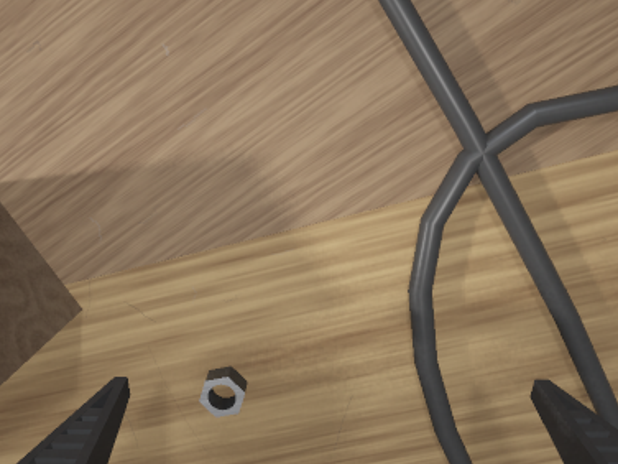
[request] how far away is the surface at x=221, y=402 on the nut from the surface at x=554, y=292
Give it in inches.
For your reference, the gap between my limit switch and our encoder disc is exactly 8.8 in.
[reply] approximately 4.1 in
